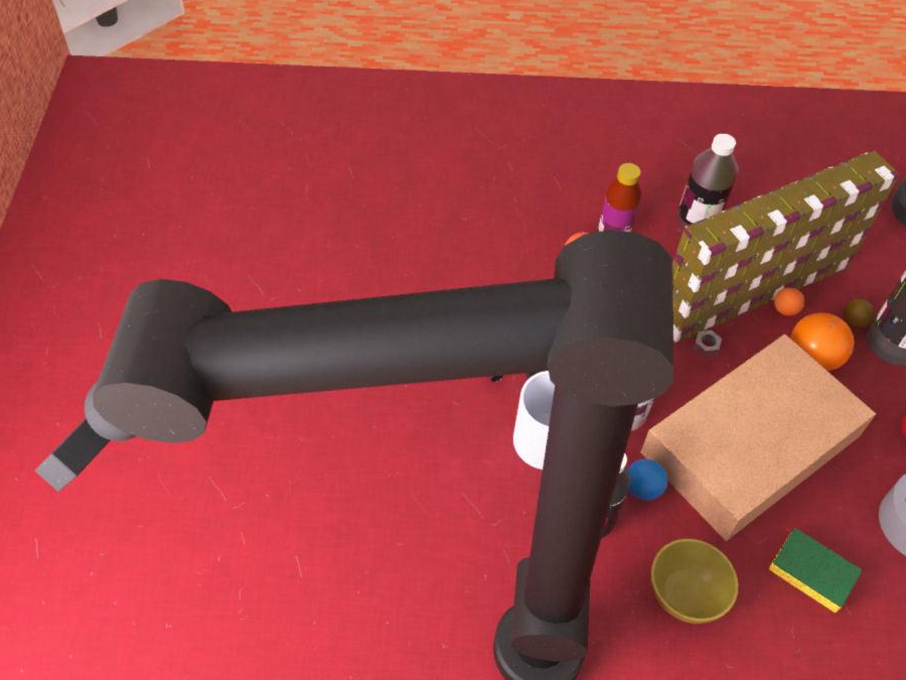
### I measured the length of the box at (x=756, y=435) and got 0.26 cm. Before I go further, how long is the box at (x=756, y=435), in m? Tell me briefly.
Roughly 0.26 metres. The 0.26 cm figure must have the wrong number or unit.

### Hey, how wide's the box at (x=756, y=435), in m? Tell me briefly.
Probably around 0.16 metres.

